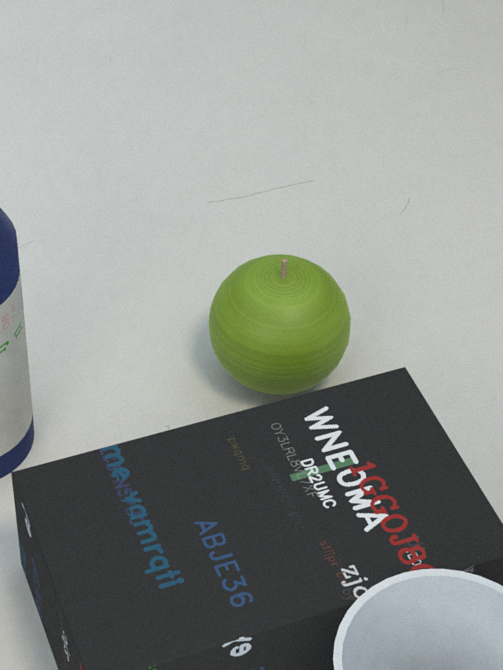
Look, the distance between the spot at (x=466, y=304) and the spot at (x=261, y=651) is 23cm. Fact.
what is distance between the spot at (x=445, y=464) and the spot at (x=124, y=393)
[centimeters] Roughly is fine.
15cm.

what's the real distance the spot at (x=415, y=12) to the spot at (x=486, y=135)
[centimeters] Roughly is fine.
11cm.

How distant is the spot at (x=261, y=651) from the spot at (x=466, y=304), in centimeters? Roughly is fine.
23cm.

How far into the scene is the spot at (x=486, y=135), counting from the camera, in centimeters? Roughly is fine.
75cm.

